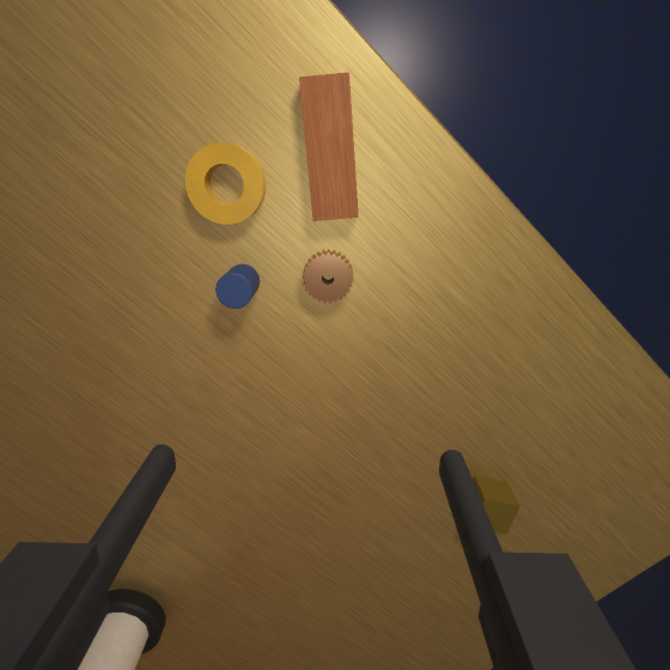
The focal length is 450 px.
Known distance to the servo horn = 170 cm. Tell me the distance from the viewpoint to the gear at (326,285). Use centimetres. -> 39.2 cm
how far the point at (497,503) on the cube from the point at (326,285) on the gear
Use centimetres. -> 27.5 cm
